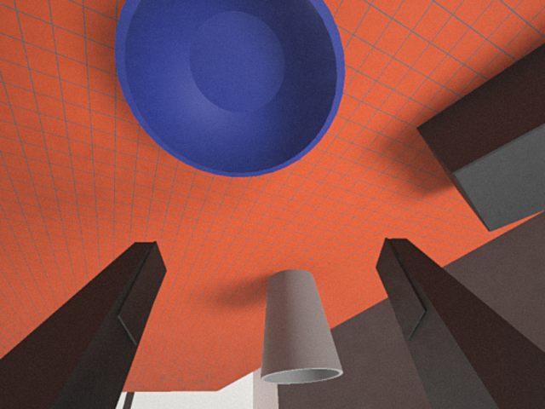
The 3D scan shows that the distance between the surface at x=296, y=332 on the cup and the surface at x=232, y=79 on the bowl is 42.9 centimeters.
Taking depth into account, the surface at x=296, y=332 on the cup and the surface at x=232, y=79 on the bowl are 42.9 centimeters apart.
